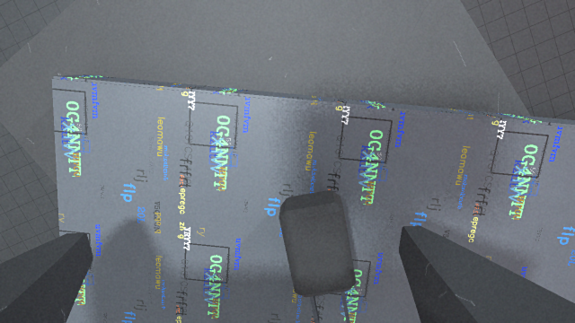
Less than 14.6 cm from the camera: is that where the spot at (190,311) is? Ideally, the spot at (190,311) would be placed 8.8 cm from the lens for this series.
no
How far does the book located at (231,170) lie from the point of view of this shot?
16.6 cm
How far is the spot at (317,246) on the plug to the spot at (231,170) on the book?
4.7 cm
